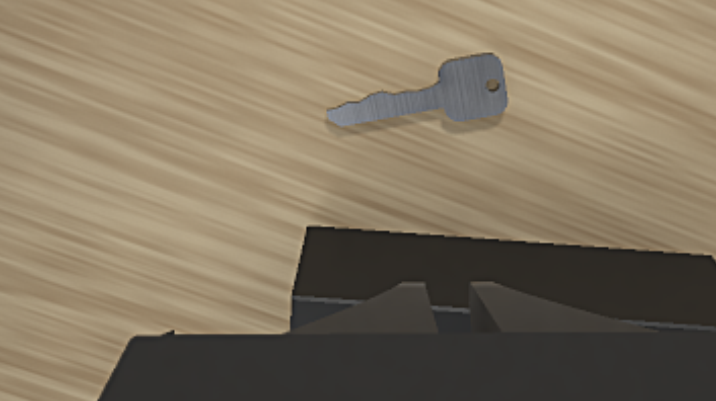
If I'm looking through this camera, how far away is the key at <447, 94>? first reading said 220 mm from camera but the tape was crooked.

Roughly 232 mm from the viewpoint.

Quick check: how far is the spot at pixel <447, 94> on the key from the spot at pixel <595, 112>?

About 44 mm, straight-line.

